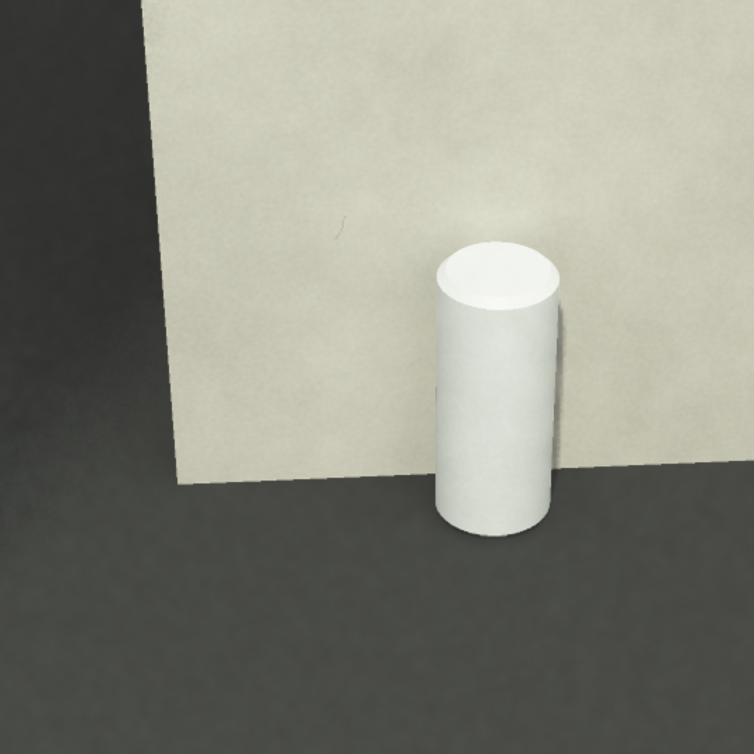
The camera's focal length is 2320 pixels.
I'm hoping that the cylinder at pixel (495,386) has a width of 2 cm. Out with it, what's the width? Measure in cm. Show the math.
Distance ≈ 34.8 cm
Edges: (436, 388), (554, 391)
Size in the image = √((554 - 436)² + (391 - 388)²) = 118 px
Actual size = distance × size in the image / focal length = 34.8 × 118 / 2320 = 1.8 cm
